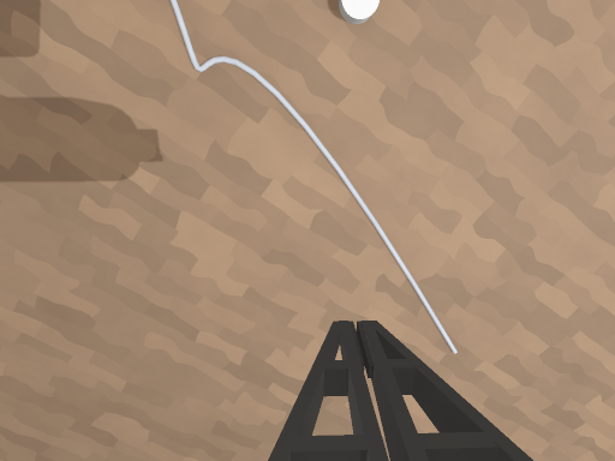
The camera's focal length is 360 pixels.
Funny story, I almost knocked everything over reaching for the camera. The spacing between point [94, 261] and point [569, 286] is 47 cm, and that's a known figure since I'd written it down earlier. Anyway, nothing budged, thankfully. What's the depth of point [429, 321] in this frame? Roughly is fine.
37 cm.
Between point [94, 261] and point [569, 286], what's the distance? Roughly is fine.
47 cm
